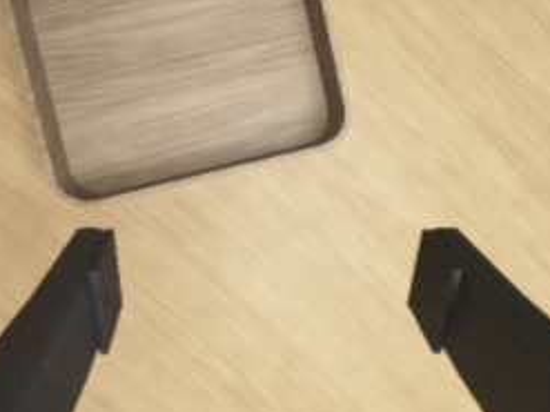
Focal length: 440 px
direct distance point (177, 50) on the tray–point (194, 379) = 23.9 cm
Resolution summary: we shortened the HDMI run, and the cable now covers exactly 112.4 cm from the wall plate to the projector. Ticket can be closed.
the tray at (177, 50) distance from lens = 28.7 cm
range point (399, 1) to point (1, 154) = 30.6 cm
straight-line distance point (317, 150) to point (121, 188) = 13.8 cm
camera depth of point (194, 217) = 31.5 cm
